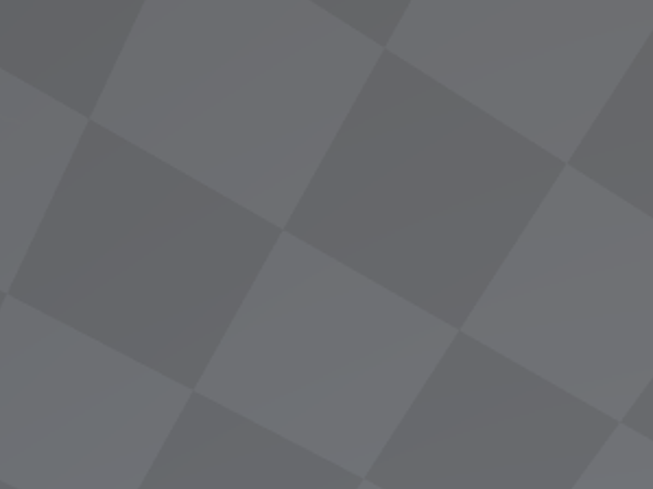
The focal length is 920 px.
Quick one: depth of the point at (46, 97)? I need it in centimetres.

13.6

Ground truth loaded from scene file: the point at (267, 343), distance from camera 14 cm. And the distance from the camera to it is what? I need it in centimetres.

14

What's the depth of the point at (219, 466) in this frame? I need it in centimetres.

14.6

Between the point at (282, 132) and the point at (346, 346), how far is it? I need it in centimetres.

3.2

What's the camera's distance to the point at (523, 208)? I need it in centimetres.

12.9

